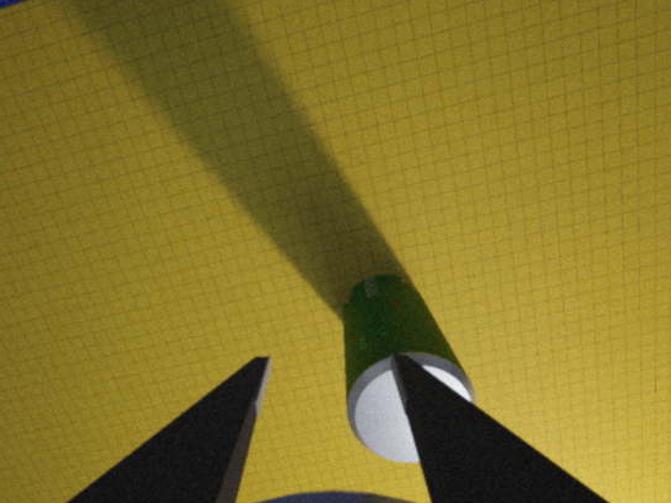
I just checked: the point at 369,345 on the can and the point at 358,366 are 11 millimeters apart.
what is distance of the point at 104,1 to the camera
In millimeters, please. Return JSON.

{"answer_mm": 196}

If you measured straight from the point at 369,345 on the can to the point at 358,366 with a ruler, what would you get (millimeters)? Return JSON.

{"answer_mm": 11}

